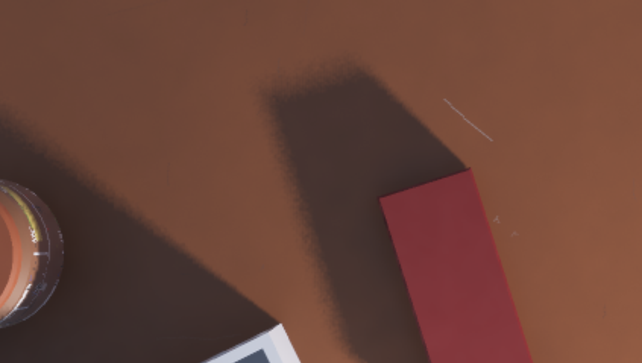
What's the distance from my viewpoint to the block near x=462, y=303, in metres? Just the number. 1.2
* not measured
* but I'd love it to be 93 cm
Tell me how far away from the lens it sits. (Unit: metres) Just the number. 1.2
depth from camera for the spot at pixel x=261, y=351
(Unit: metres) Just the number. 1.23
